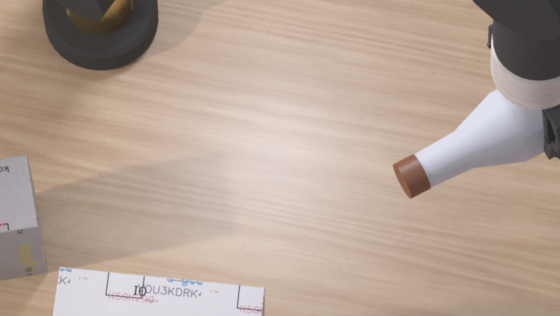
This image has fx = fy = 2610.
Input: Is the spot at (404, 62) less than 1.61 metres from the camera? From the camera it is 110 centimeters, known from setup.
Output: yes
